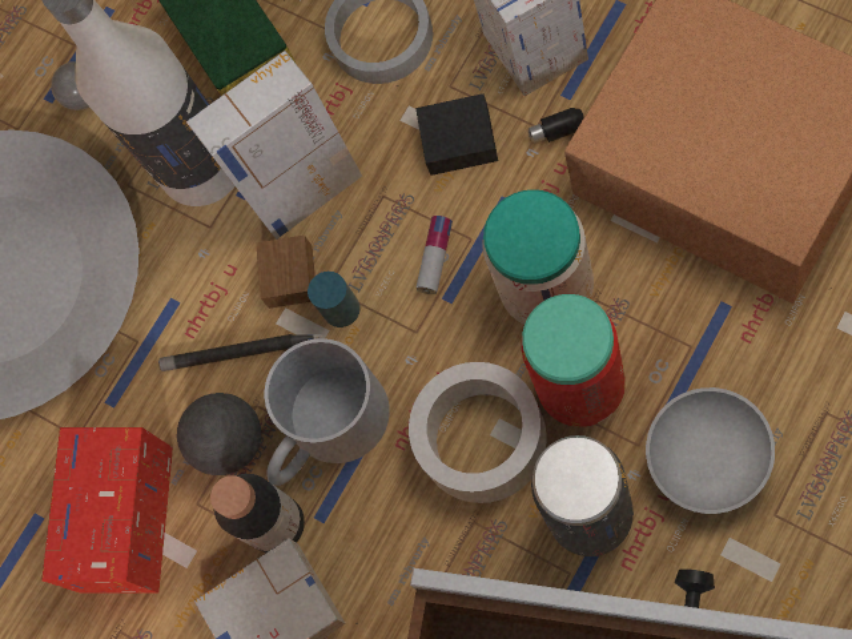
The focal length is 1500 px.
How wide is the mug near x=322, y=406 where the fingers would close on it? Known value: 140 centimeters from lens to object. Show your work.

Depth: about 140.0 cm, as given
Edges: (272, 419), (380, 383)
Size in pixels = sqrt((380 - 272)^2 + (419 - 383)^2) = 114 px
Physical size = depth * size in pixels / focal length = 140.0 * 114 / 1500 = 10.6 cm
